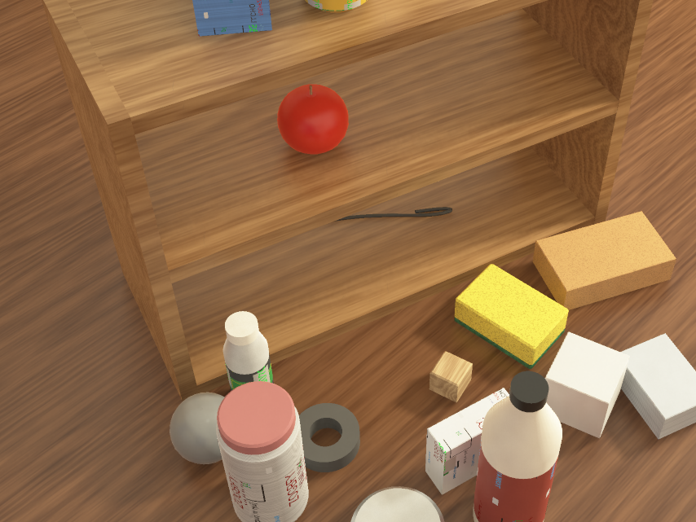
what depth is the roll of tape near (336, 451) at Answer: 970 mm
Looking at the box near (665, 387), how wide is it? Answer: 93 mm
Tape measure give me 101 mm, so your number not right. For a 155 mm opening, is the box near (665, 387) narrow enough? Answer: Yes
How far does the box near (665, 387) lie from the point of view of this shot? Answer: 1097 mm
